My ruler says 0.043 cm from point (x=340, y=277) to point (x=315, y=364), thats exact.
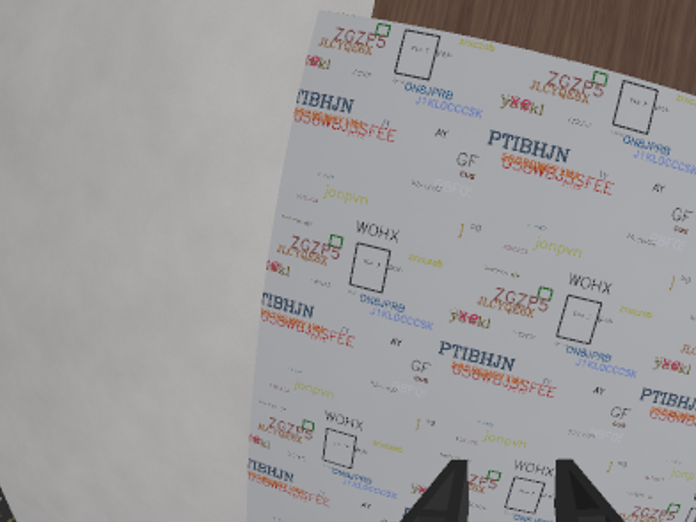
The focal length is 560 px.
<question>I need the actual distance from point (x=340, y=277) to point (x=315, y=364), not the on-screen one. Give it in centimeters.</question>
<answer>It looks closer to 4 cm, so I'd double-check that 0.043 cm.</answer>
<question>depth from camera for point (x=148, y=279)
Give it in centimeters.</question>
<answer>The depth is 25.9 cm.</answer>
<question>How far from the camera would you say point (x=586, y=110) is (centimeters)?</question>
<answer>Around 18.7 cm.</answer>
